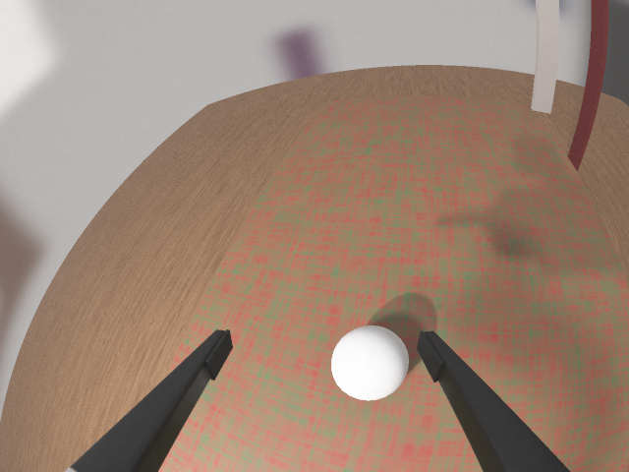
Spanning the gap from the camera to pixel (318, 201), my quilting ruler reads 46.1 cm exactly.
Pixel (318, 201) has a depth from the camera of 46.1 cm.
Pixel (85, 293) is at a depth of 204.7 cm.
